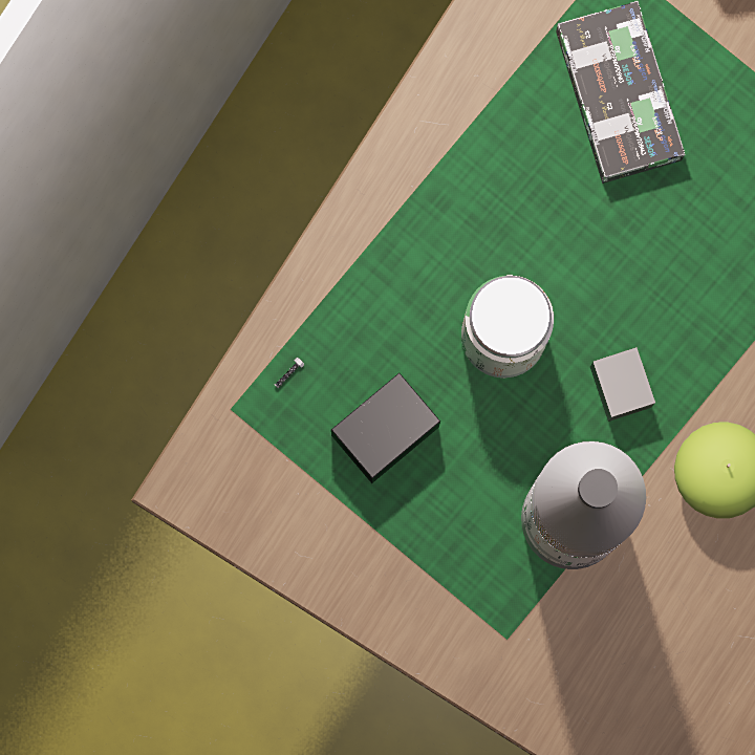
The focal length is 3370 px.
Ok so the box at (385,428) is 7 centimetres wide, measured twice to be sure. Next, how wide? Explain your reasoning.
Real span ≈ 7.0 cm (as stated)
No estimate is needed, so the answer is 7.0 cm.
